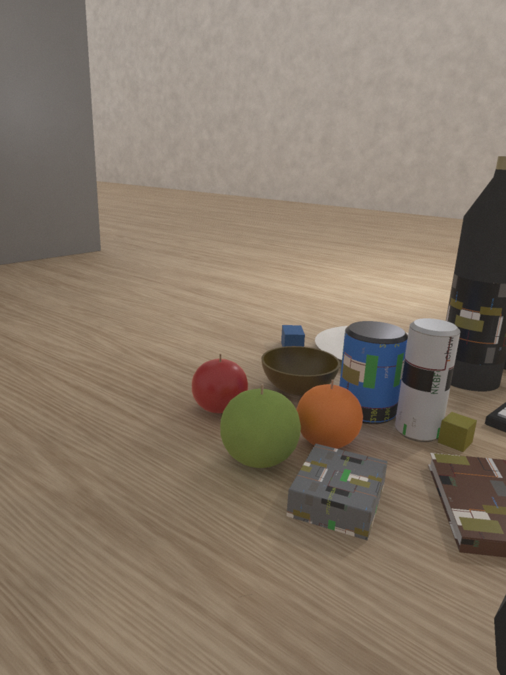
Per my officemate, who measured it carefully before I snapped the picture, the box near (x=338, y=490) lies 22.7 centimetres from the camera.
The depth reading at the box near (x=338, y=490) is 22.7 centimetres.
